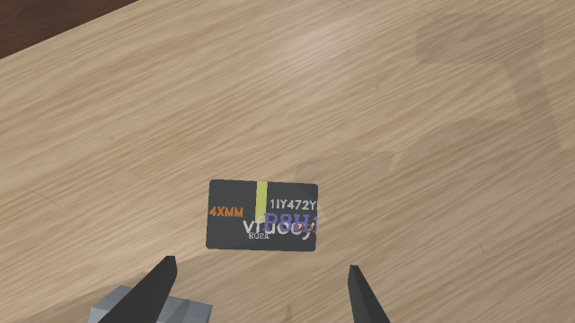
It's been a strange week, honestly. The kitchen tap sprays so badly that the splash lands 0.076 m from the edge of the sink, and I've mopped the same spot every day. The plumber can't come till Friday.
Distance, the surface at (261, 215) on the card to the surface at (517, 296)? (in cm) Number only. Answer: 22.3
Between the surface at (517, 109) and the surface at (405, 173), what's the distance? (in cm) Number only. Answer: 11.5
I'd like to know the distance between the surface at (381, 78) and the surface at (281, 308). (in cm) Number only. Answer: 20.2
